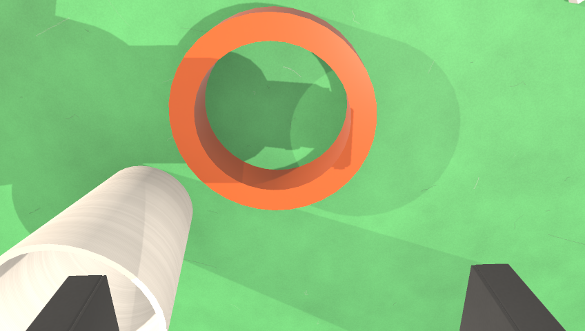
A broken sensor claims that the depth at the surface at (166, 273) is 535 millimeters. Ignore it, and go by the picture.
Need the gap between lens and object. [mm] 188 millimeters
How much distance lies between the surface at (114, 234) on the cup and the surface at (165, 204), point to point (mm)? 46 millimeters
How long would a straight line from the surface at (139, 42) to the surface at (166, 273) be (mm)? 116 millimeters
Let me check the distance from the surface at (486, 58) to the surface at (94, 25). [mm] 197 millimeters
